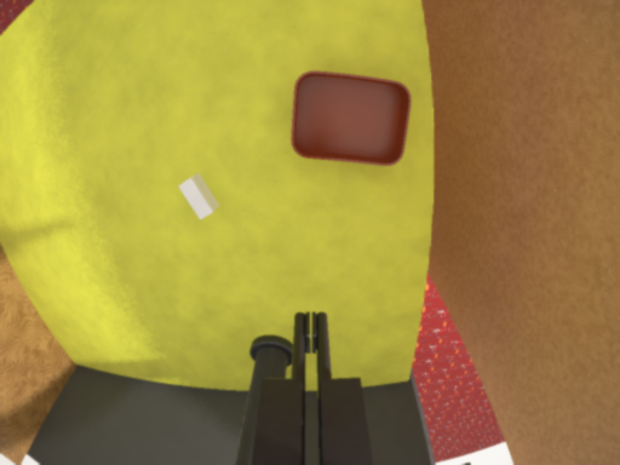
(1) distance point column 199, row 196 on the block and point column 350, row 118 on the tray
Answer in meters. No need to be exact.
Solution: 0.22
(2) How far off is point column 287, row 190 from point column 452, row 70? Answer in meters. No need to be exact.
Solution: 0.52
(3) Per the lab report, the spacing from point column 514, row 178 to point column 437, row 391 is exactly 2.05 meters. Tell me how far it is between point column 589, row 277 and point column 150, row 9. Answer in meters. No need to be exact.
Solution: 0.69
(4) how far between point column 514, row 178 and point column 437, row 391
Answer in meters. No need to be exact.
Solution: 2.05
